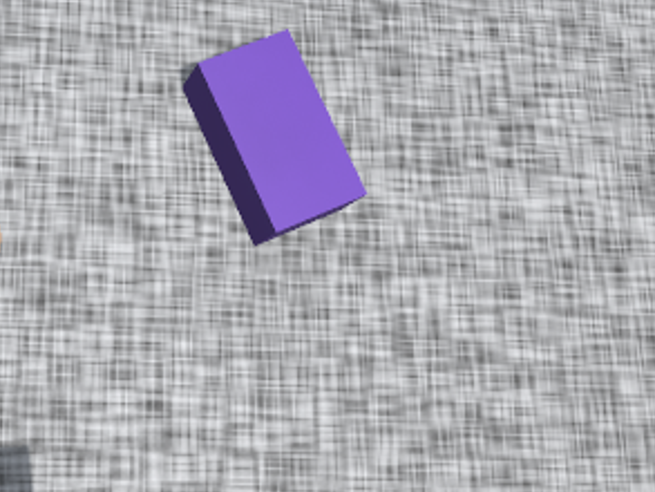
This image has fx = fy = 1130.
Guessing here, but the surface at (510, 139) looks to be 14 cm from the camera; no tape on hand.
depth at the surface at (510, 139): 45 cm
